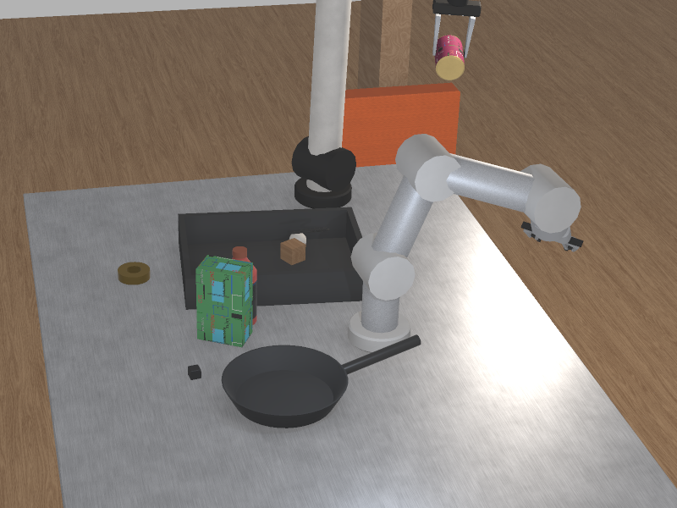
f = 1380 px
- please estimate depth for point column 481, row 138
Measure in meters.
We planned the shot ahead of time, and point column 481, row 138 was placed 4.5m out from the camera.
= 4.5
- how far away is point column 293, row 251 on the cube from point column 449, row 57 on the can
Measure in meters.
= 0.6
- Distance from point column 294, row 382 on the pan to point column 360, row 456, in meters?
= 0.2
